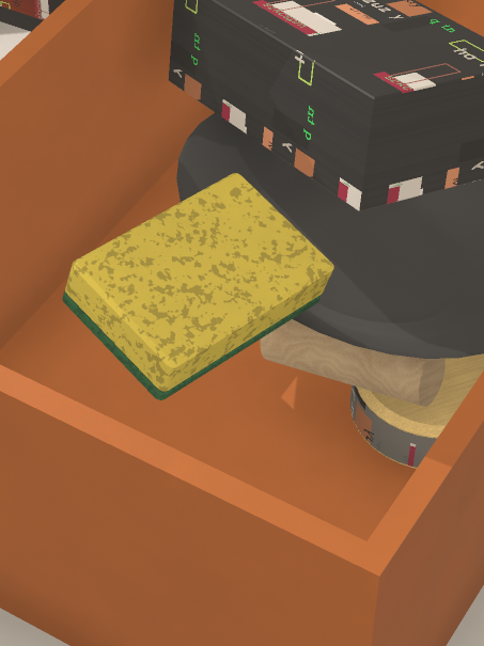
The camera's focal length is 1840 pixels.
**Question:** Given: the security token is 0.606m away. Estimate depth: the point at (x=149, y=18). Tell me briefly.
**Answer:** 0.99m or so.

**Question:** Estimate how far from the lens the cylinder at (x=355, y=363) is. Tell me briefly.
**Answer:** 0.909m or so.

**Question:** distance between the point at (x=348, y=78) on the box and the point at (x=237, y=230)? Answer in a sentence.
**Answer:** That's roughly 0.092m.

